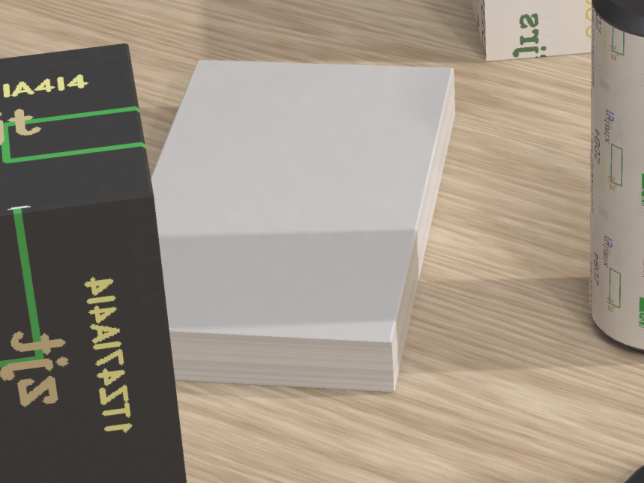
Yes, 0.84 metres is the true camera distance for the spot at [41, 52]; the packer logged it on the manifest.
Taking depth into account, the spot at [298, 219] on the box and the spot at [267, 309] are 0.05 metres apart.
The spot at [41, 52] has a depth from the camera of 0.84 metres.
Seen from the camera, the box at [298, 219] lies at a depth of 0.71 metres.
